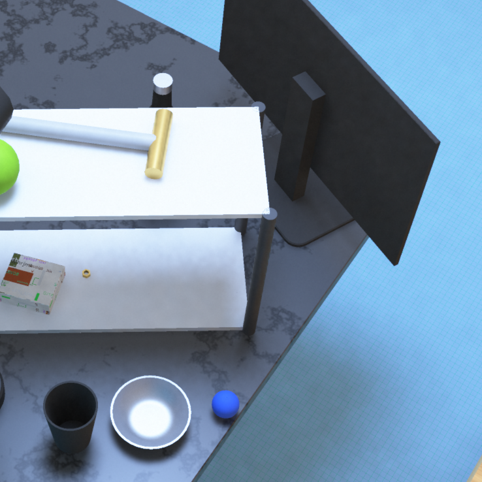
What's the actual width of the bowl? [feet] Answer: 0.4 feet
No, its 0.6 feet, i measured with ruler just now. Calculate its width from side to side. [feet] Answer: 0.6 feet
